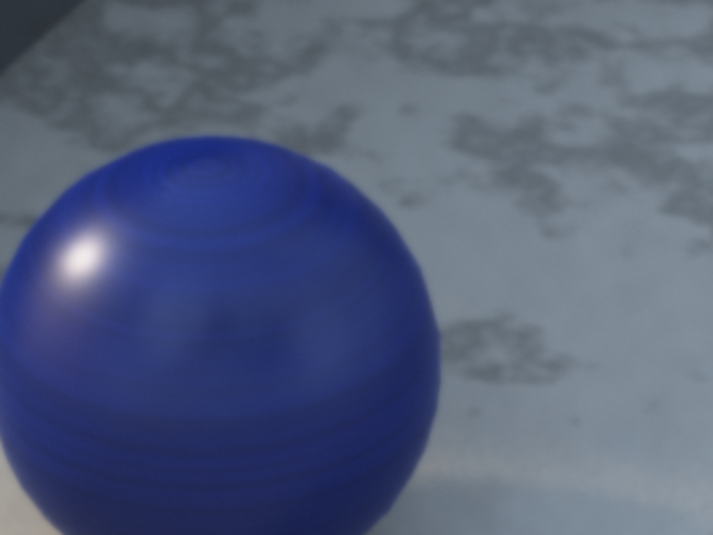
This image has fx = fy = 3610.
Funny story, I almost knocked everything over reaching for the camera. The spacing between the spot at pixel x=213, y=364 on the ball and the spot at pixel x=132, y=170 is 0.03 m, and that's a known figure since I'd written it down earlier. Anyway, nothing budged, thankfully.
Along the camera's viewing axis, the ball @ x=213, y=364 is 0.42 m out.
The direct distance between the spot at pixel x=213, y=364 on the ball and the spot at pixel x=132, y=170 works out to 0.03 m.
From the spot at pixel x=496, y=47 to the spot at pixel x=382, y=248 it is 0.15 m.
